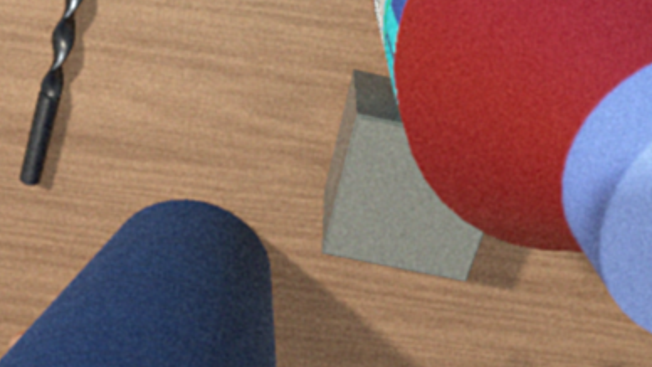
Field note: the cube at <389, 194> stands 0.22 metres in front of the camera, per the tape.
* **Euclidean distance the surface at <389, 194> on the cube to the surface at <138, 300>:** 0.08 metres
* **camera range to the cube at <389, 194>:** 0.22 metres
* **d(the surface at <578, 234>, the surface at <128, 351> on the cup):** 0.12 metres
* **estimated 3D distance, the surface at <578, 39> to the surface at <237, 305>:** 0.15 metres
